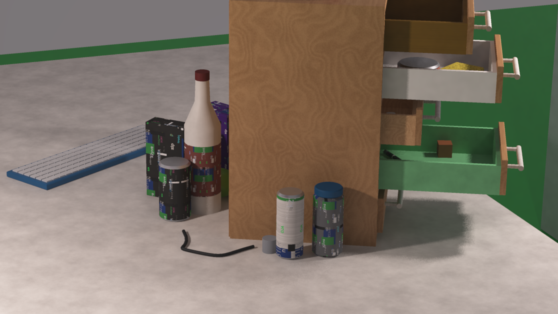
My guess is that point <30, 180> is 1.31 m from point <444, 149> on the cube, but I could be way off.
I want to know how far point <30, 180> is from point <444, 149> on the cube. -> 0.9 m
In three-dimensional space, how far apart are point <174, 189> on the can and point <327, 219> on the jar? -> 0.35 m
